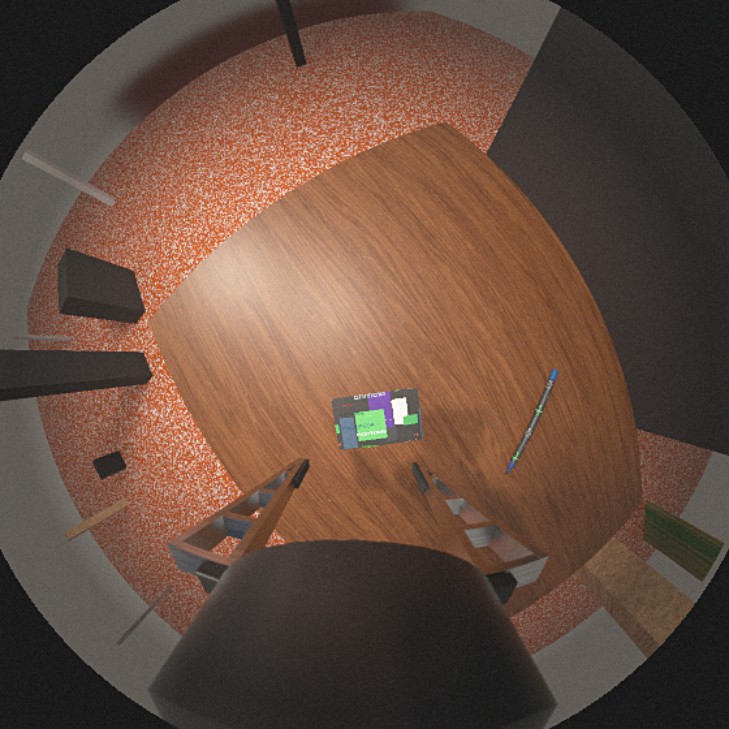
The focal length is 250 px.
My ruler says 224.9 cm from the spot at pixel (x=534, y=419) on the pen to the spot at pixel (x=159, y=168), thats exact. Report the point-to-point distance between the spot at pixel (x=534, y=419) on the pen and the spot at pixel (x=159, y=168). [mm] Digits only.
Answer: 2249
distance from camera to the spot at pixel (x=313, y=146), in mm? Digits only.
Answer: 917
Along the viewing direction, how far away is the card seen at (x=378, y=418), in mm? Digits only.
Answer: 193
